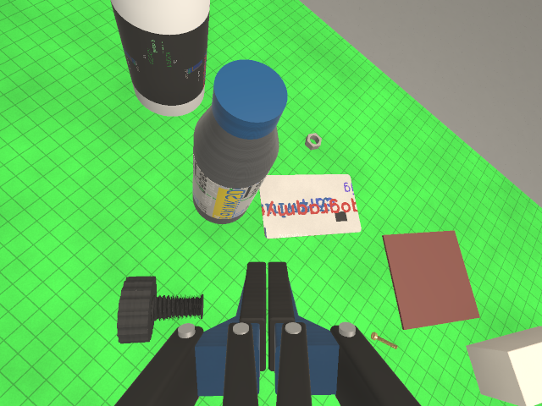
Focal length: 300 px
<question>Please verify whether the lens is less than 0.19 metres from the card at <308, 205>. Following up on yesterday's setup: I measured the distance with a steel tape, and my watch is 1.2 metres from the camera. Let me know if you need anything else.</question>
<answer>no</answer>
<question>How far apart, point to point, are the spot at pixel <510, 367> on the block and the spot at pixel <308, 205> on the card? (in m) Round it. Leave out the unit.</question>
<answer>0.19</answer>
